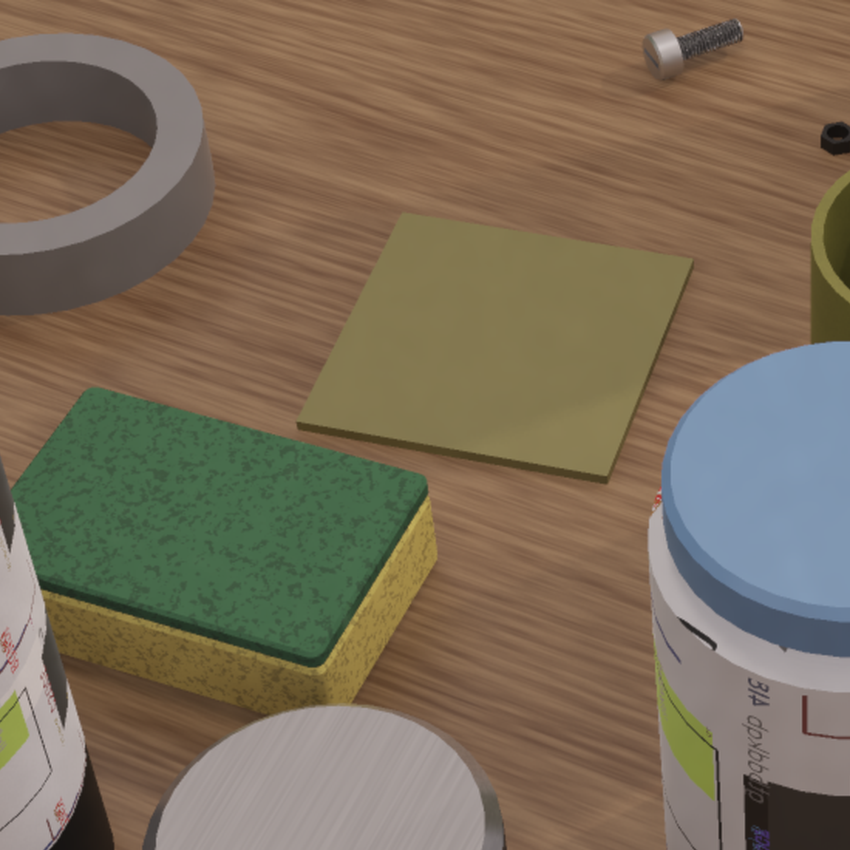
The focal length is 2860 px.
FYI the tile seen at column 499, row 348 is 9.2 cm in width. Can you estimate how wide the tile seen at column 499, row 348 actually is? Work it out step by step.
Real span ≈ 9.2 cm (from the question)
Answer: 9.2 cm
